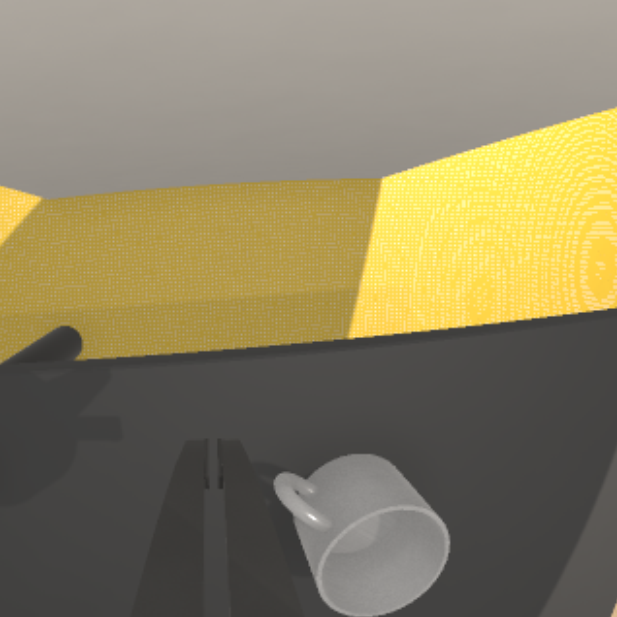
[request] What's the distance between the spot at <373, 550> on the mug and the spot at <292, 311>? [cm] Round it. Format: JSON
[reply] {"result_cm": 89}
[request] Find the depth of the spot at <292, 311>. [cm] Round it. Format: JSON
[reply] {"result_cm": 122}
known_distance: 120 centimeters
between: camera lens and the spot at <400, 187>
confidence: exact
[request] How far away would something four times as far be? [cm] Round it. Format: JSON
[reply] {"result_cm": 480}
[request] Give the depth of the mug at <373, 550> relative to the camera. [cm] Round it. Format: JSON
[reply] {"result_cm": 34}
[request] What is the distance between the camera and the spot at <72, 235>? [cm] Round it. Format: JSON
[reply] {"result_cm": 104}
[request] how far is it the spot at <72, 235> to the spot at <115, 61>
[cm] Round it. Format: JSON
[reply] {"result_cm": 85}
